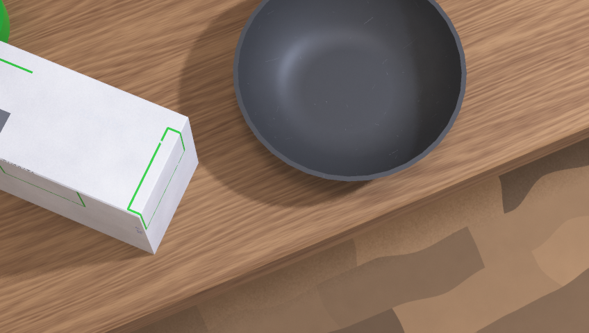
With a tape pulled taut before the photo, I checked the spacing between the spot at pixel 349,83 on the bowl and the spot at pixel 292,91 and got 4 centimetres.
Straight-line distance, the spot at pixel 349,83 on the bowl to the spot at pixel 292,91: 4 centimetres.
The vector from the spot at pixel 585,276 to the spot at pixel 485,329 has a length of 15 centimetres.
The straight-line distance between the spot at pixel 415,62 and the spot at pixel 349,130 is 7 centimetres.
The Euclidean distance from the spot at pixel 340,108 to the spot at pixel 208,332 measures 83 centimetres.
